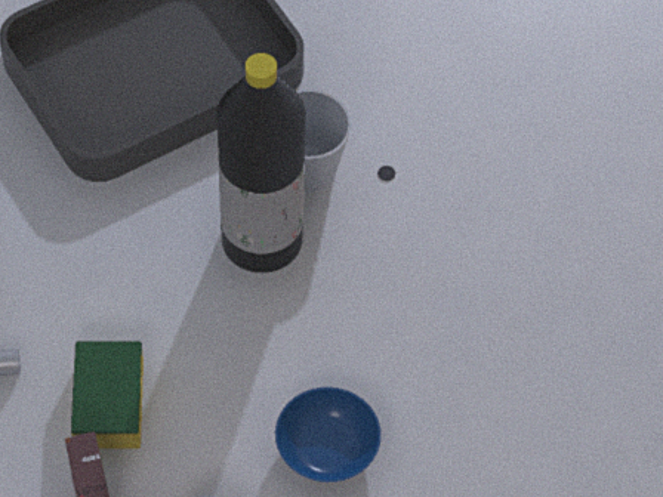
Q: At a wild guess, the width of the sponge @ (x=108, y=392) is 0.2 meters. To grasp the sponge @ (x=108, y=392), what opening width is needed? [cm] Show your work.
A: Depth ≈ 212.4 cm
Endpoints: (73, 394), (141, 394)
Size in pixels = 141 − 73 = 68 px
Focal length ≈ 2100 px
Real size = depth × size in pixels ÷ focal length = 212.4 × 68 ÷ 2100 = 6.9 cm
